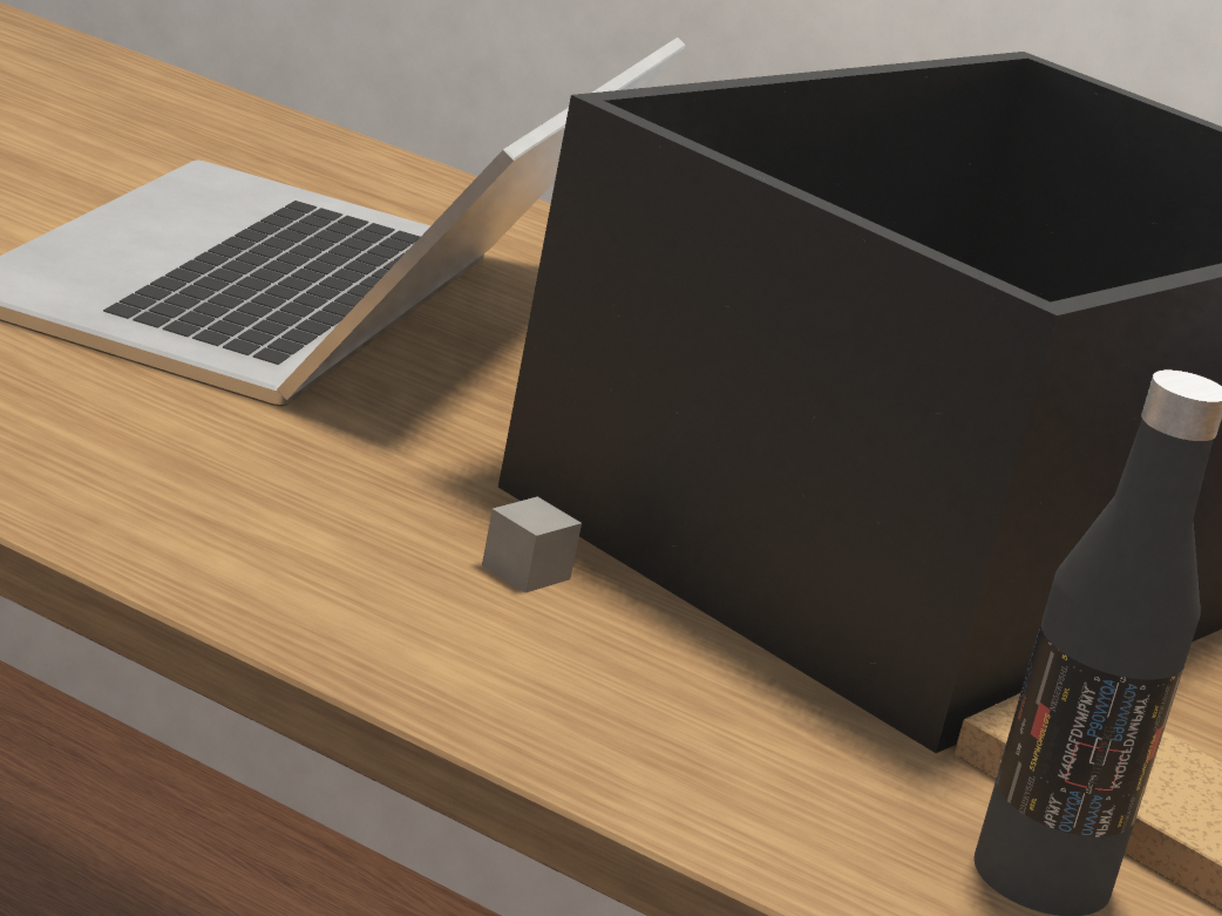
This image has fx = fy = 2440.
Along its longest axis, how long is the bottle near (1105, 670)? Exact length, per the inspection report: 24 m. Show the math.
24 m can't be right, so I'll go by the picture.
Distance from the camera ~ 99.0 cm
Opposite edges: (1030, 908), (1195, 375)
Apparent span = sqrt((1195 - 1030)**2 + (908 - 375)**2) = 558 px
Actual span = distance from the camera * apparent span / focal length = 99.0 * 558 / 2440 = 22.6 cm
